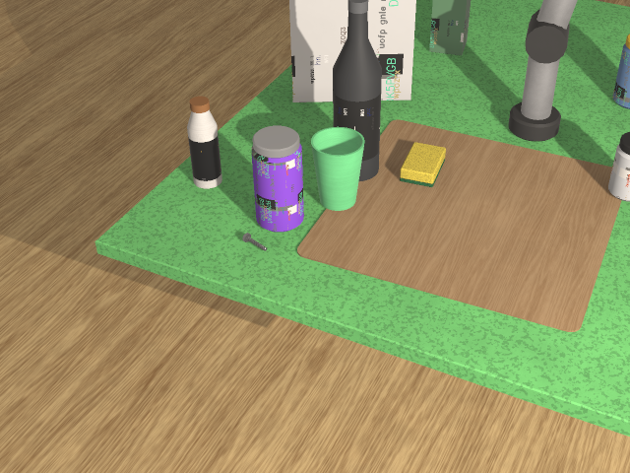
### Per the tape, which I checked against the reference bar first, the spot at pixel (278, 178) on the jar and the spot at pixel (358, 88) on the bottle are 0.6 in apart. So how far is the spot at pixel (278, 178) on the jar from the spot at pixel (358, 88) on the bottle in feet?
About 0.6 feet, going by the photo. Is 0.6 in a typo?

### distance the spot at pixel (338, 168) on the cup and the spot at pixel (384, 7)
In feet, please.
1.2 feet

